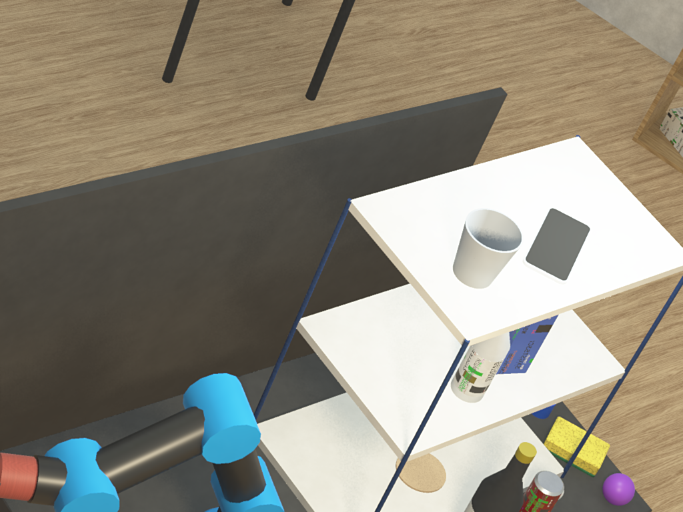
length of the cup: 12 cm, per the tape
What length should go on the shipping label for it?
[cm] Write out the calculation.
True size = 12.0 cm (from the question)
So the length is 12.0 cm.
